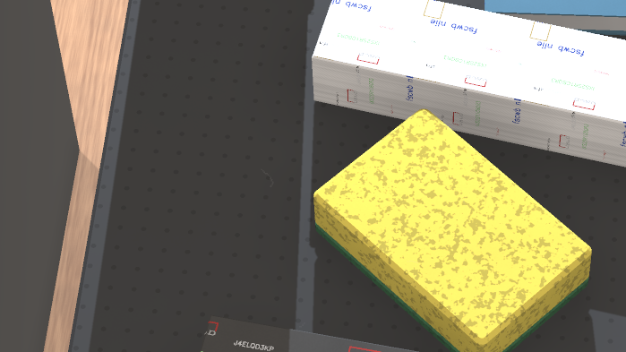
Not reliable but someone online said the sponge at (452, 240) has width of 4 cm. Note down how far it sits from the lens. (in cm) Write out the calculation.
Actual size ≈ 7.5 cm
Endpoints: (395, 301), (506, 176)
Size in pixels = √((506 - 395)² + (301 - 176)²) = 167 px
Focal length ≈ 2530 px
Depth = focal length · actual size / size in pixels = 2530 · 7.5 / 167 = 113.6 cm
